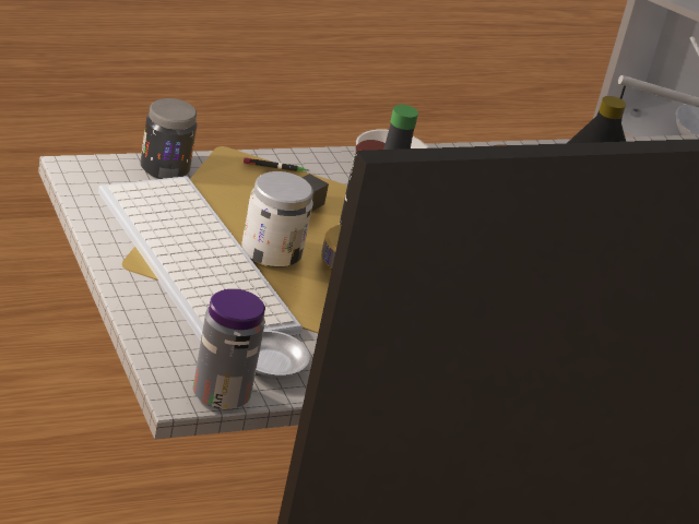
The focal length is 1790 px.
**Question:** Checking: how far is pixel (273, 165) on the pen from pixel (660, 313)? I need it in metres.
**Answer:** About 0.98m.

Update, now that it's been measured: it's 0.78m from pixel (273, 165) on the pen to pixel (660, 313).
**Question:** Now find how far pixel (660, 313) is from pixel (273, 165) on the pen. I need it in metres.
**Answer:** 0.78m.

